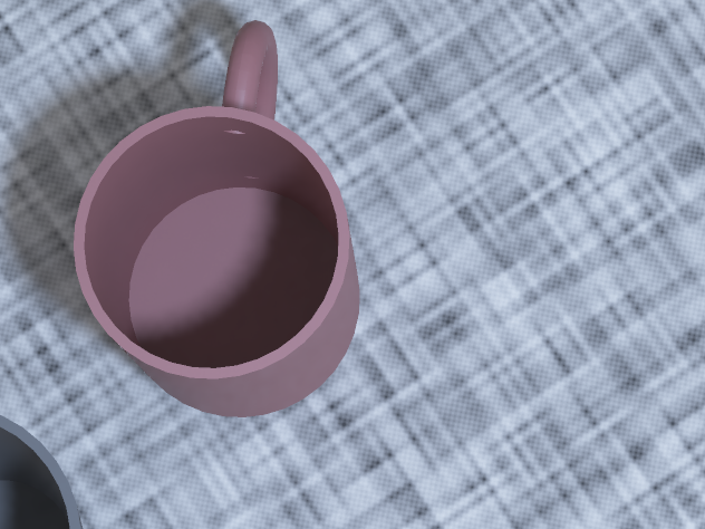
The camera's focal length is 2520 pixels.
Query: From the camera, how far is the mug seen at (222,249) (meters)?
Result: Depth: 0.811 m.
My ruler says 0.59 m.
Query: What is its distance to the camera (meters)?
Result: Based on your figure, 0.59 m.
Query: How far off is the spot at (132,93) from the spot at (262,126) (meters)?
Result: It comes to 0.092 m.
